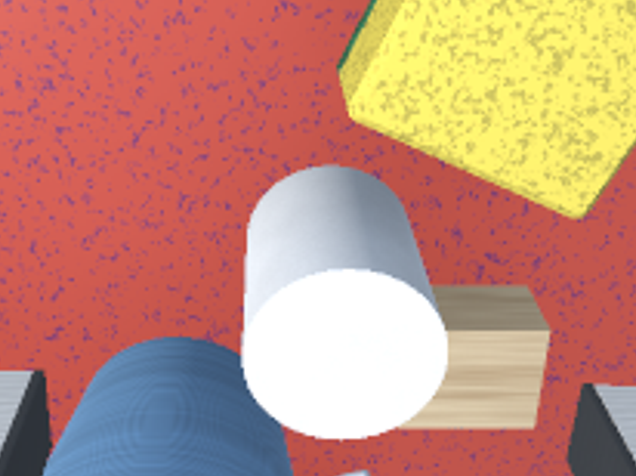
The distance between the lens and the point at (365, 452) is 0.256 m.
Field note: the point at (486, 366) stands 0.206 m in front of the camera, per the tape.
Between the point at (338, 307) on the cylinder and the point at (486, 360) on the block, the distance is 0.057 m.
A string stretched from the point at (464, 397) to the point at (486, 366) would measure 0.01 m.
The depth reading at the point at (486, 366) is 0.206 m.
